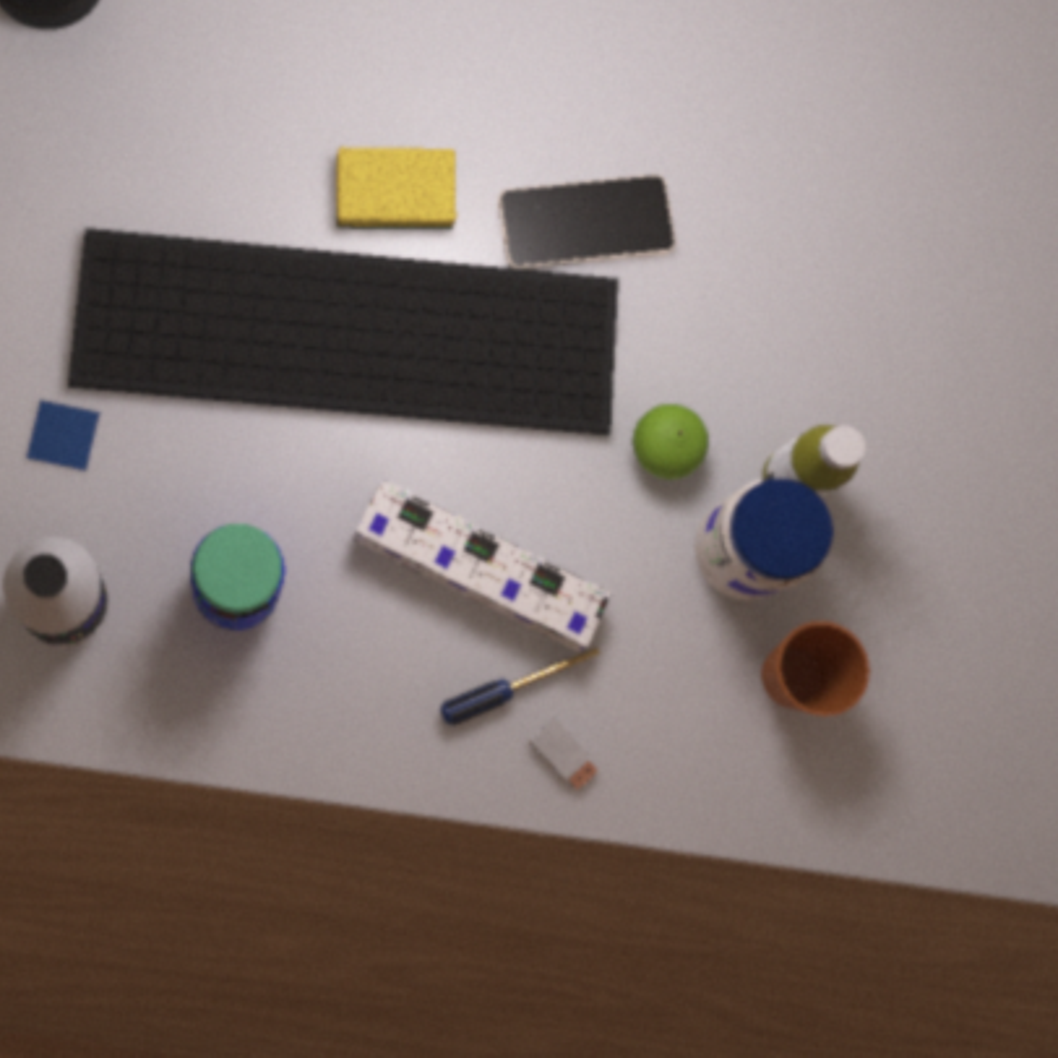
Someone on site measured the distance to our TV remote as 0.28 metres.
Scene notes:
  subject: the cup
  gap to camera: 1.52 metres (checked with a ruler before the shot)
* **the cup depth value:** 1.52 metres
